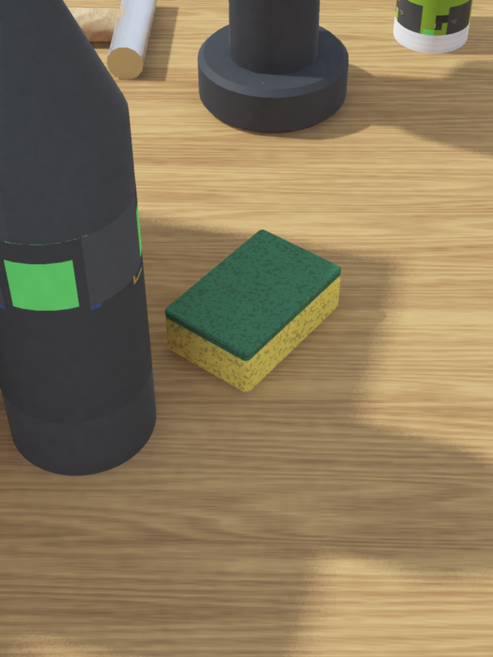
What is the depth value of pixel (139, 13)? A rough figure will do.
approx. 83 cm

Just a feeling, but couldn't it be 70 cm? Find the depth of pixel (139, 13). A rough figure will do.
approx. 83 cm

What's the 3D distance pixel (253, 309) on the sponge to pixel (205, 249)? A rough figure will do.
approx. 10 cm

